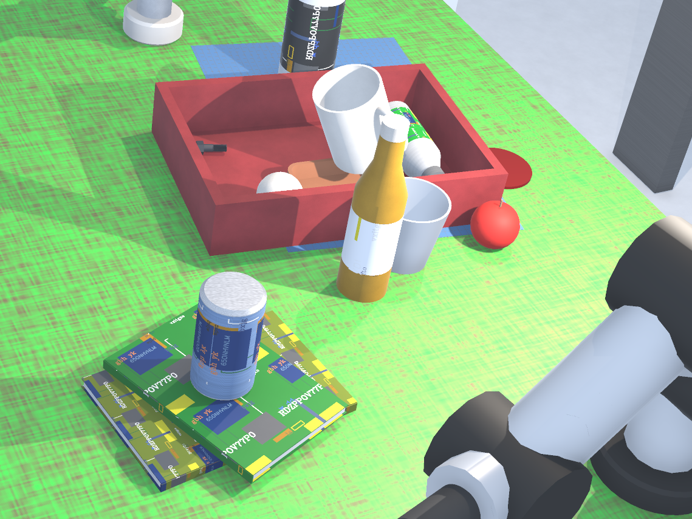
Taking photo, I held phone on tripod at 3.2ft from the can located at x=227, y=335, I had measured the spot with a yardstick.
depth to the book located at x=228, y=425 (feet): 3.3
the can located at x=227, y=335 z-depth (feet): 3.2
